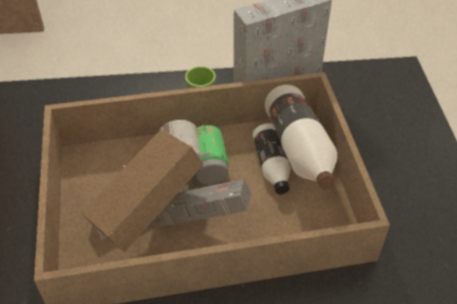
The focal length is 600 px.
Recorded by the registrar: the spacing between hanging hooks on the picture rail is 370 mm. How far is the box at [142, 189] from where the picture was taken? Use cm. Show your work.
Physical span ~ 20.9 cm
Endpoints: (102, 233), (184, 142)
Span in the image = sqrt((184 - 102)**2 + (233 - 142)**2) = 122 px
Distance from the camera = focal length * physical span / span in the image = 600 * 20.9 / 122 = 102.8 cm
